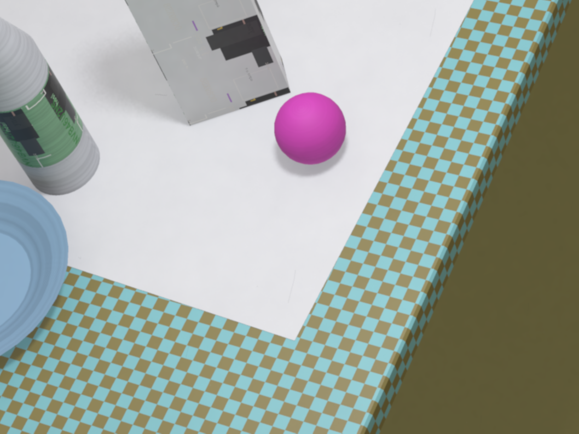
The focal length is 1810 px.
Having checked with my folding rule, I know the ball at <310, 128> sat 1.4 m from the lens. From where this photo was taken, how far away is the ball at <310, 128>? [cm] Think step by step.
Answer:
Distance = 140.0 cm, as given
There's nothing to calculate: the depth is 140.0 cm.
